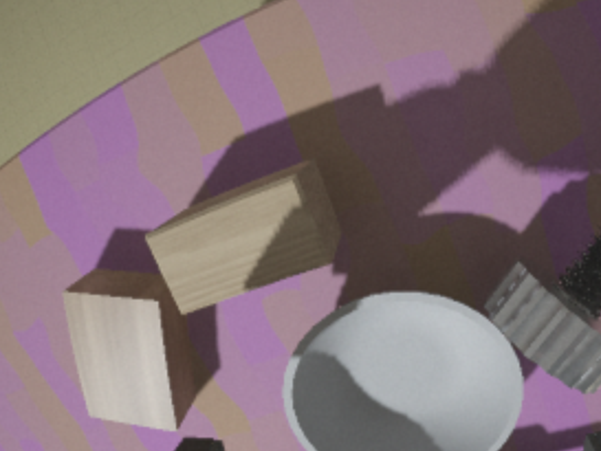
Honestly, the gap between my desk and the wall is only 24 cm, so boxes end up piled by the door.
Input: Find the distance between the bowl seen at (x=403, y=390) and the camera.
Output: Somewhere near 17.8 cm.
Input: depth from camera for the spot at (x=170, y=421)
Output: About 17.6 cm from the camera.
